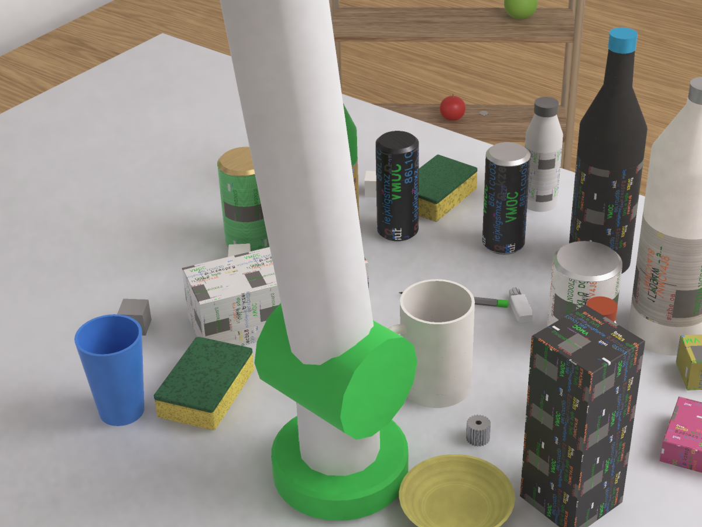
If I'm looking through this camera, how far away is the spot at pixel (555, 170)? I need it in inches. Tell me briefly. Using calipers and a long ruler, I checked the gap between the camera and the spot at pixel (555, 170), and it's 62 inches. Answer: 62 inches, as you mentioned.
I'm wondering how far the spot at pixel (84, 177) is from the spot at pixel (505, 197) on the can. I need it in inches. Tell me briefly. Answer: Straight line: 23.7 inches.
